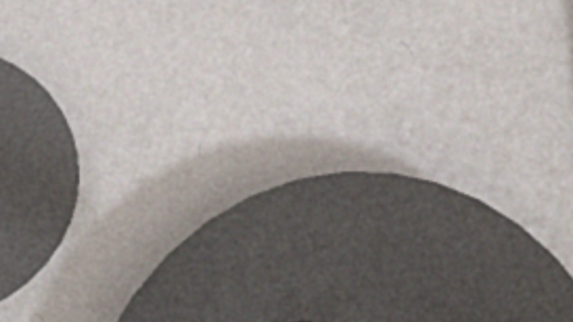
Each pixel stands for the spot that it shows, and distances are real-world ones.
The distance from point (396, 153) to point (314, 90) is 0.038 m.
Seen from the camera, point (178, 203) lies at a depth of 0.222 m.
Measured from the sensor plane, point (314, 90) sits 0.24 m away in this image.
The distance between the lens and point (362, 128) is 0.245 m.
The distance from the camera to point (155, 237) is 0.222 m.
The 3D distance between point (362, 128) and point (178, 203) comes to 0.074 m.
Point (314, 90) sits 0.24 m from the camera.
